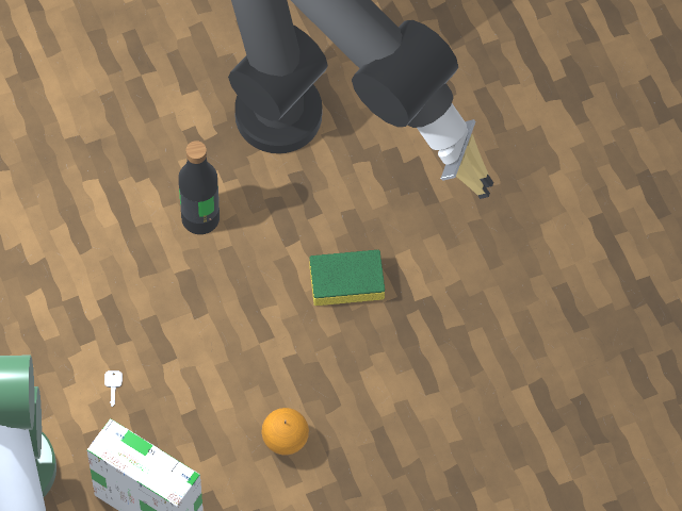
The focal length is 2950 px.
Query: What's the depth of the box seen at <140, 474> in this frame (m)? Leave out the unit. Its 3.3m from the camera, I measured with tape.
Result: 3.3
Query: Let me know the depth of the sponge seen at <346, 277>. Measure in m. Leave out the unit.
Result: 3.54
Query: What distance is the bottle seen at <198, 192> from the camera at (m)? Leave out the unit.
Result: 3.49
